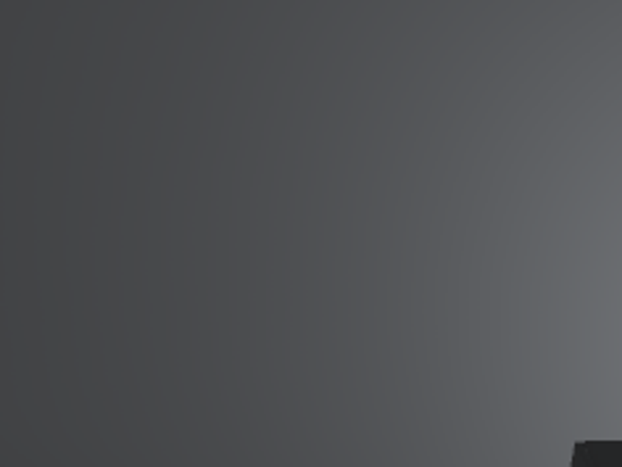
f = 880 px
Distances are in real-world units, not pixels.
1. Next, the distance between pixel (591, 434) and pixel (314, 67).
About 12.6 cm
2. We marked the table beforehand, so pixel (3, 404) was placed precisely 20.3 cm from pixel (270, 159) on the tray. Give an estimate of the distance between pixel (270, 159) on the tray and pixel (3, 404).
20.3 cm
